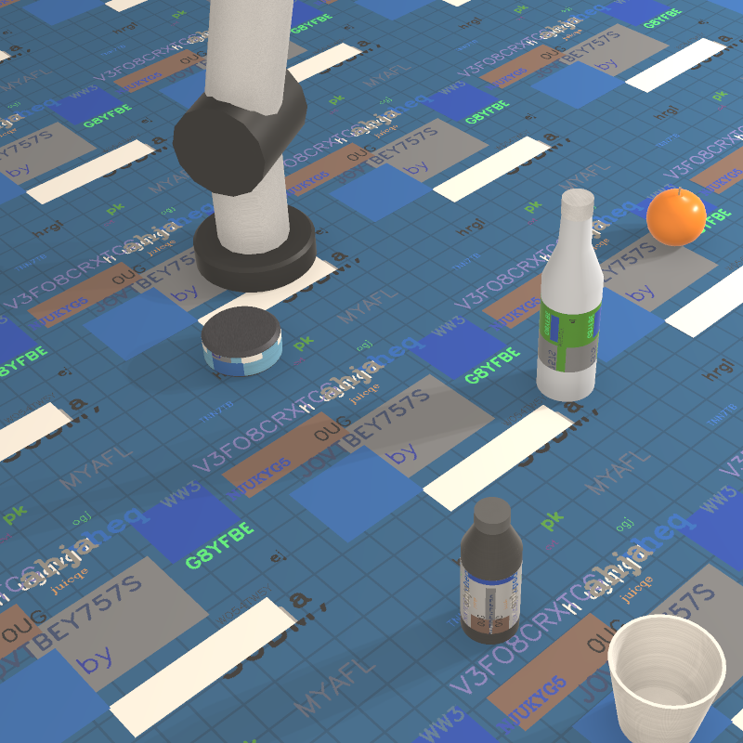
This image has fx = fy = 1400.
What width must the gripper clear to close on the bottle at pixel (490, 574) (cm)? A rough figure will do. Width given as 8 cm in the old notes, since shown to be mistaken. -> Maybe 5 cm.
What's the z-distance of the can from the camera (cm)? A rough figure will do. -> Depth: 148 cm.
